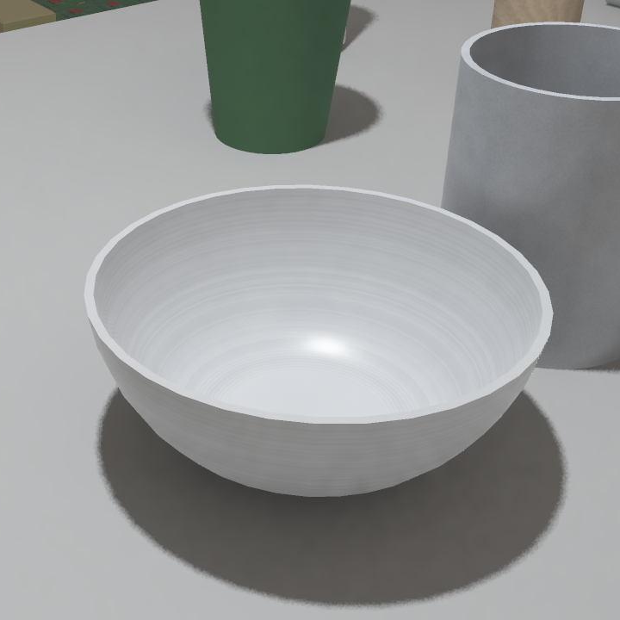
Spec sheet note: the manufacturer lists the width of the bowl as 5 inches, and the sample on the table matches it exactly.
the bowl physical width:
5 inches
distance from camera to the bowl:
16 inches
